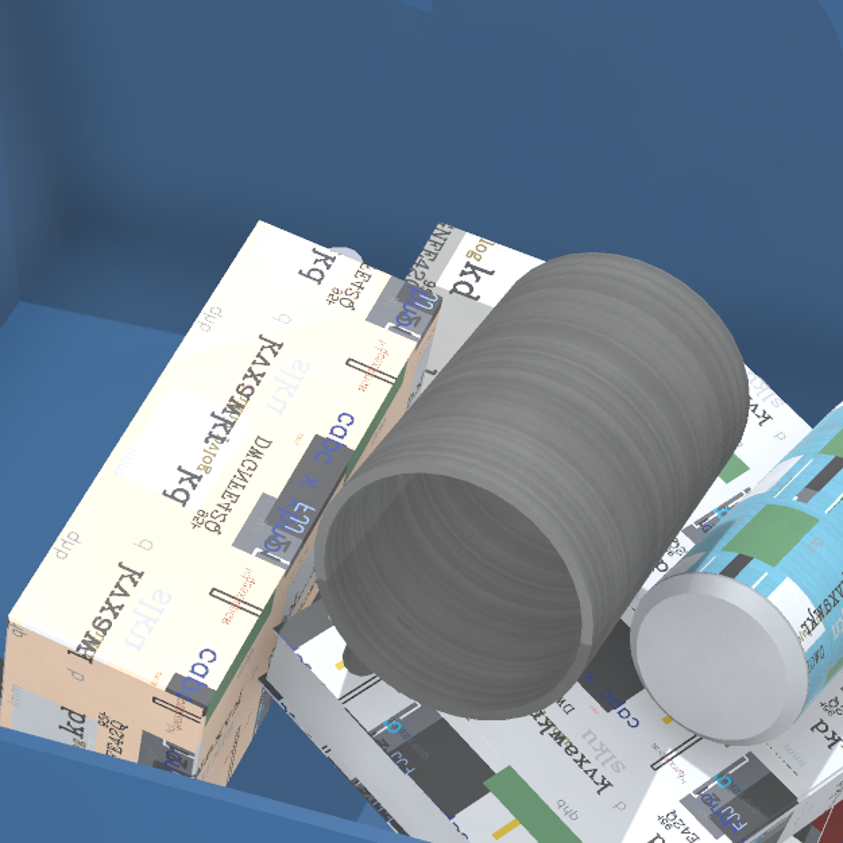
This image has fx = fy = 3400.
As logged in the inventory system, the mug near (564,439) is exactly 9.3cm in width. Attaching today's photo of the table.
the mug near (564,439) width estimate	9.3cm
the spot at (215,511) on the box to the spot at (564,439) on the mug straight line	15.8cm
